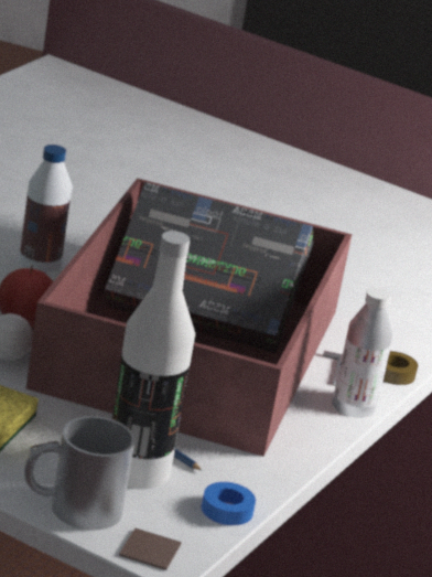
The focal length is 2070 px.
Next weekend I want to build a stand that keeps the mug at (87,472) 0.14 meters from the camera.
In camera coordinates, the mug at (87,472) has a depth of 2.21 meters.
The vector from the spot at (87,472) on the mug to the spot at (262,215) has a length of 0.58 meters.
